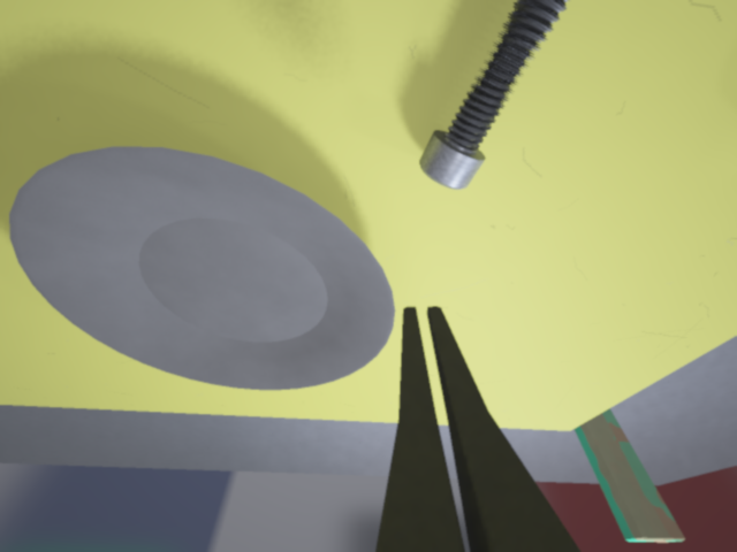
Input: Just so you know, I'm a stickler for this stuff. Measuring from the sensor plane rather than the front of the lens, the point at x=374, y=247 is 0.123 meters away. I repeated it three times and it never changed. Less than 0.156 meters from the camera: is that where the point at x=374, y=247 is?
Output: Yep.
